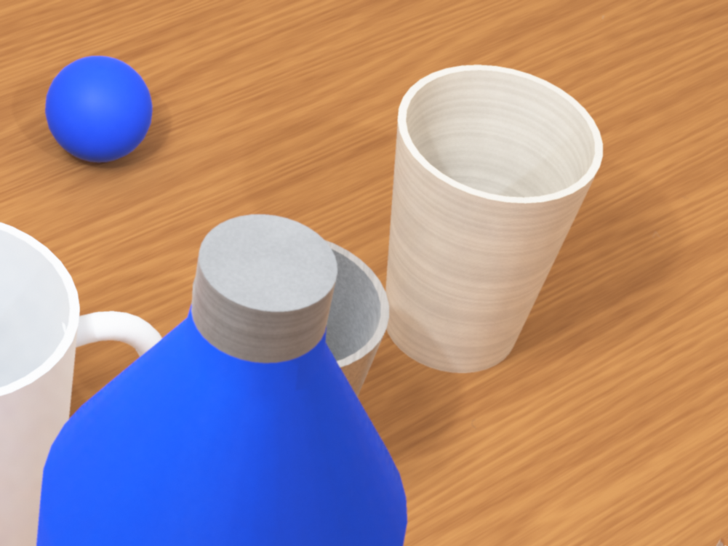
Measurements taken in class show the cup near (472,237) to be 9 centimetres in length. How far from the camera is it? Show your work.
True span ~ 9.0 cm (as stated)
Edge pixels: (483, 369), (505, 68)
Span in the image = sqrt((505 - 483)**2 + (369 - 68)**2) = 302 px
Focal length ~ 2190 px
Distance = focal length * true span / span in the image = 2190 * 9.0 / 302 = 65.3 cm
